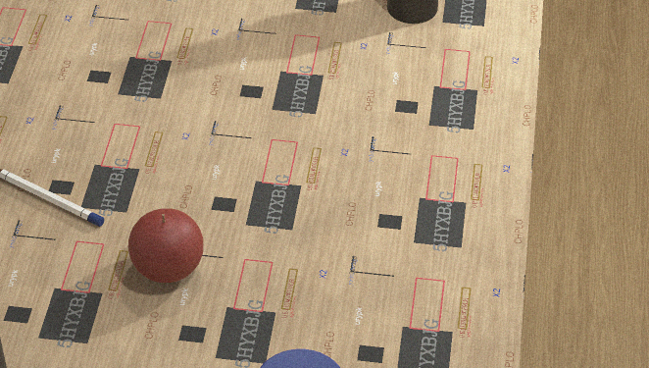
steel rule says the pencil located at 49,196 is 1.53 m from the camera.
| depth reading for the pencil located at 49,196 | 1.53 m. |
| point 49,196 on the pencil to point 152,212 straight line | 0.13 m. |
